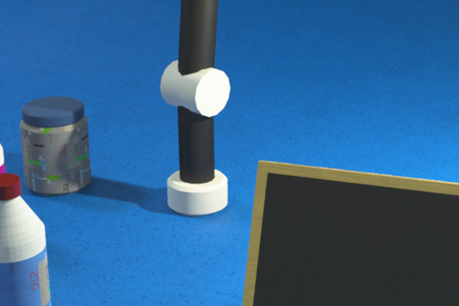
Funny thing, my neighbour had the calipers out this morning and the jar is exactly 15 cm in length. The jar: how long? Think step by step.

Real span ≈ 15.0 cm (your figure)
There's nothing to calculate: the length is 15.0 cm.
